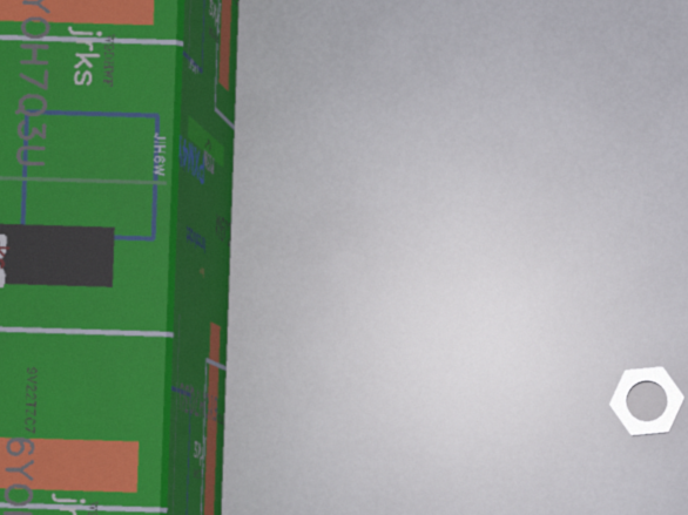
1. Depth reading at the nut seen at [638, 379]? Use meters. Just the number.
0.367
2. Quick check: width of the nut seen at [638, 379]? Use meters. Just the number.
0.011
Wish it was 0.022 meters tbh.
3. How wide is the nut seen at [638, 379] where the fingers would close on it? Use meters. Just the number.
0.011
